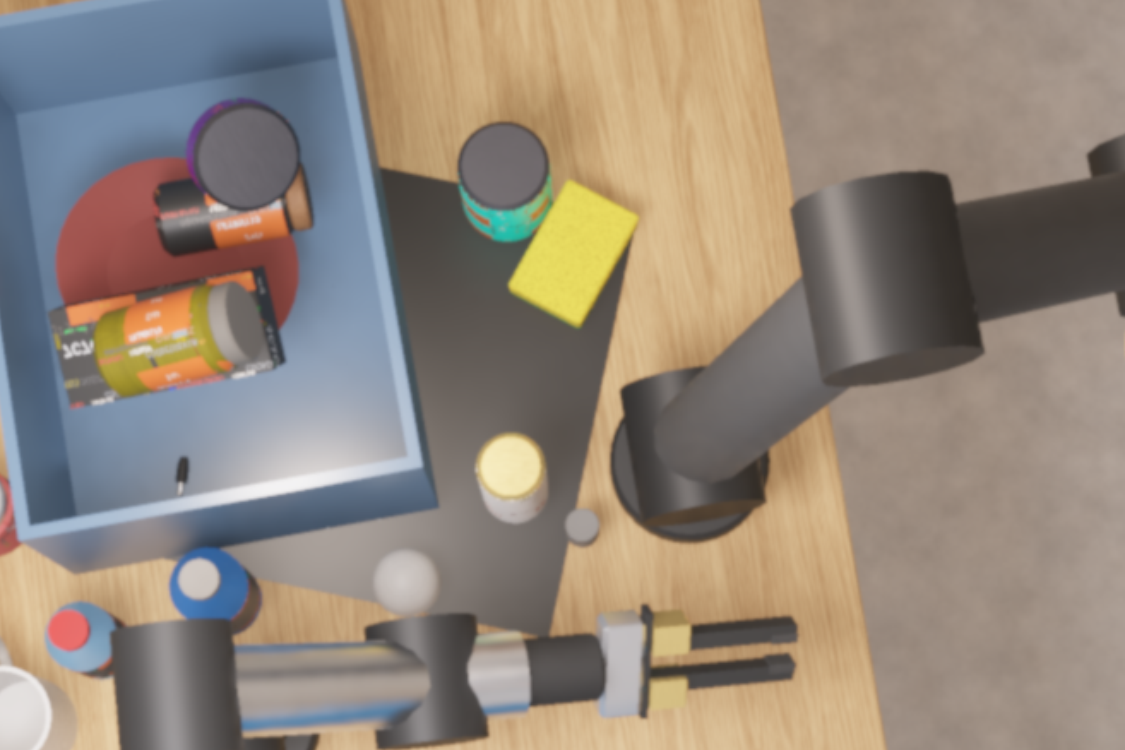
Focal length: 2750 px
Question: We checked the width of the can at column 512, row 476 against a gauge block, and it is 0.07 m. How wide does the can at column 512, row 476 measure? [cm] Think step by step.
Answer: Real size ≈ 7.0 cm (given)
There's nothing to calculate: the width is 7.0 cm.
